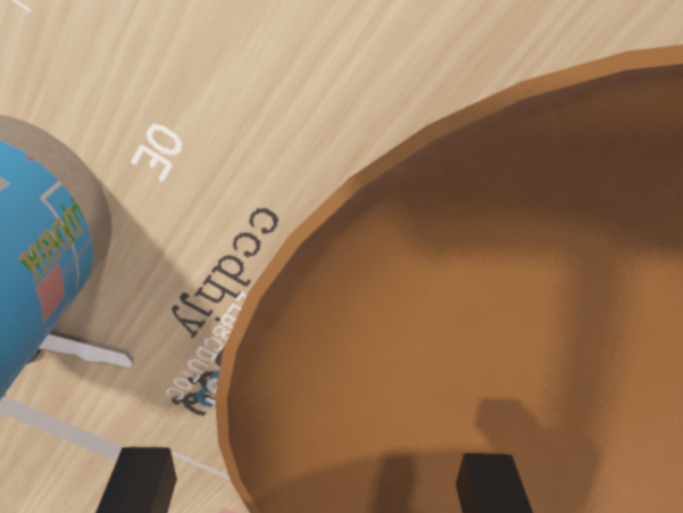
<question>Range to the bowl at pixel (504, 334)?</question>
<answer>17.2 centimeters</answer>
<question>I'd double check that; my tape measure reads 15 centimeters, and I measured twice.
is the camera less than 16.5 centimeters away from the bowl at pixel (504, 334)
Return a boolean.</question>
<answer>true</answer>
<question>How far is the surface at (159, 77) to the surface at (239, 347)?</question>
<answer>6.4 centimeters</answer>
